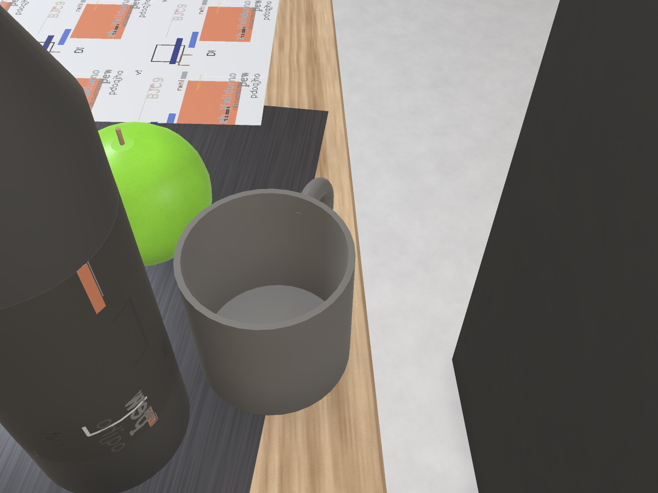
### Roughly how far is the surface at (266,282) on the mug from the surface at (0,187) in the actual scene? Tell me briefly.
About 21.7 centimeters, straight-line.

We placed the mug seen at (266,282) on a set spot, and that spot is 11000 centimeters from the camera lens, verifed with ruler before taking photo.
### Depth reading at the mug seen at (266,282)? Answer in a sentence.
That 11000 centimeters doesn't fit this picture. I'd estimate 37.2 centimeters.

